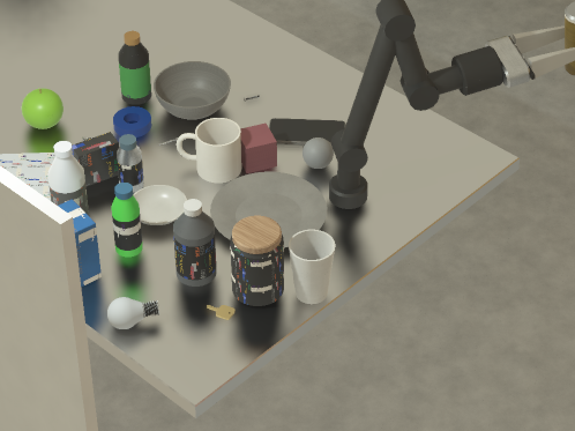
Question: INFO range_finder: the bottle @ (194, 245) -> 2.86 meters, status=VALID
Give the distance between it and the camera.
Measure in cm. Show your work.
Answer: Distance: about 286.0 cm, as given
No estimate is needed, so the answer is 286.0 cm.
